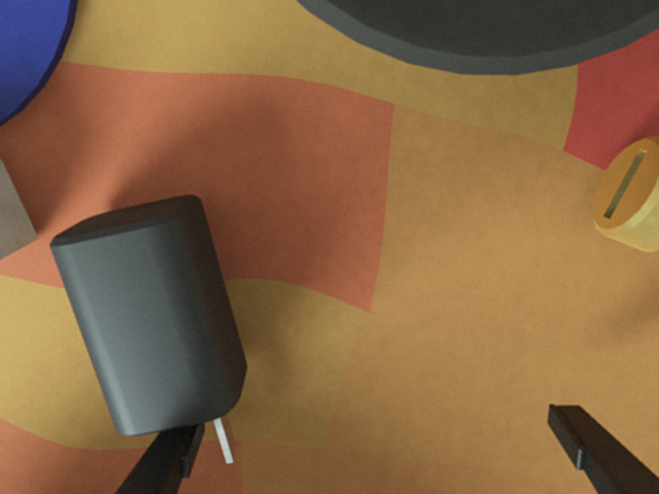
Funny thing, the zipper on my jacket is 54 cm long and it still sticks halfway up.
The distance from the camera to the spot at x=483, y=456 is 15.3 cm.
